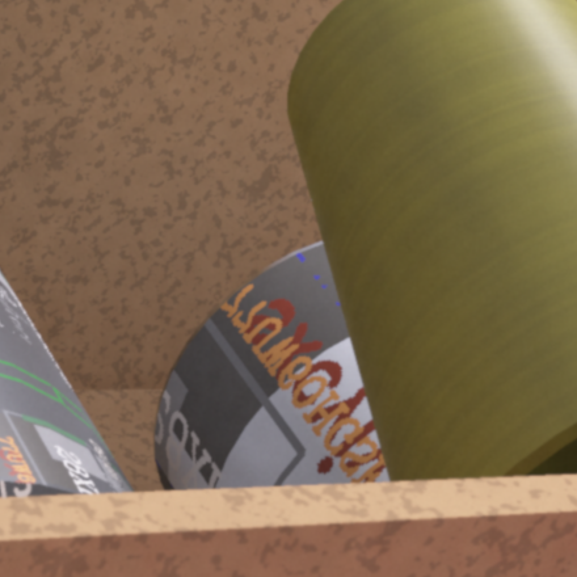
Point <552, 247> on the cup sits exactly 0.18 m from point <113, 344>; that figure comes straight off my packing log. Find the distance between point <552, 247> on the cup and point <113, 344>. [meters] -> 0.18
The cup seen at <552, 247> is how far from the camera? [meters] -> 0.23
